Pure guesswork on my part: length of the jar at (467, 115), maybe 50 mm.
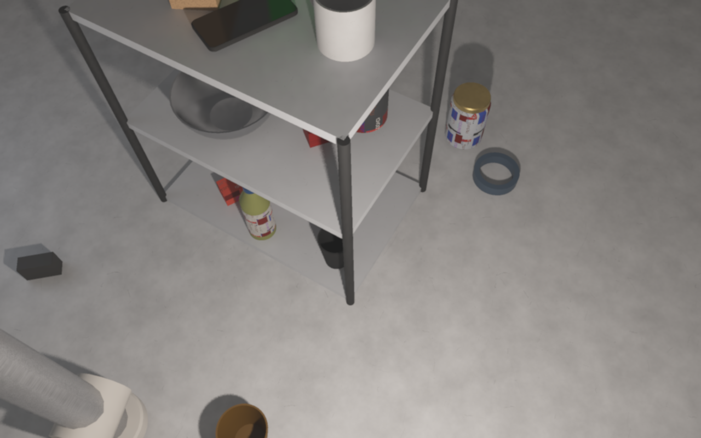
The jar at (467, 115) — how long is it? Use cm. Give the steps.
Distance from the camera ≈ 132.6 cm
Endpoints: (459, 148), (475, 82)
Apparent span = √((475 − 459)² + (148 − 82)²) = 68 px
Focal length ≈ 600 px
Actual span = distance from the camera × apparent span / focal length = 132.6 × 68 / 600 = 15.0 cm
